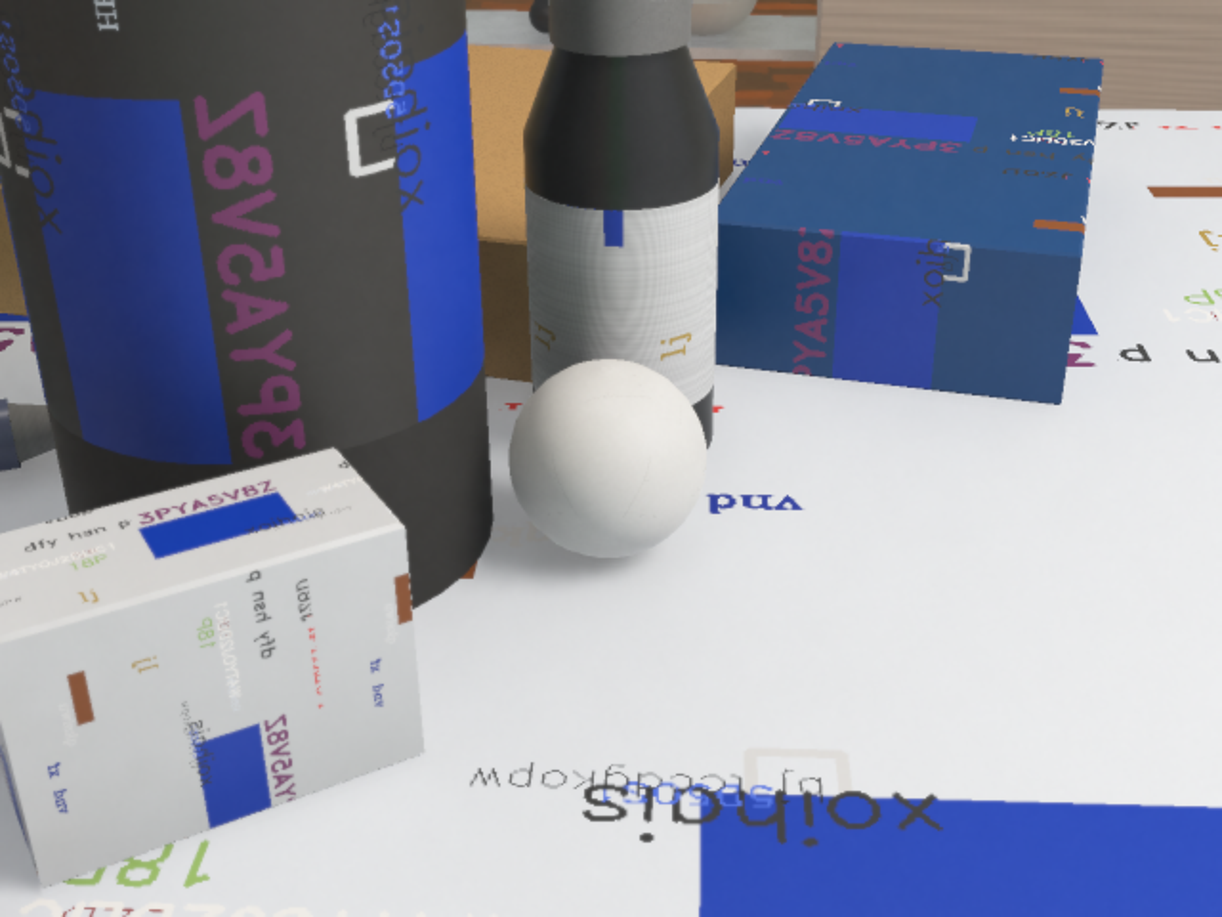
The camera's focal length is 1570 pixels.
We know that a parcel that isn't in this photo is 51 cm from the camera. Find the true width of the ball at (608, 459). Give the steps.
Distance ≈ 31.5 cm
Opposite edges: (537, 528), (677, 389)
Size in pixels = √((677 - 537)² + (528 - 389)²) = 197 px
True size = distance × size in pixels / focal length = 31.5 × 197 / 1570 = 4.0 cm
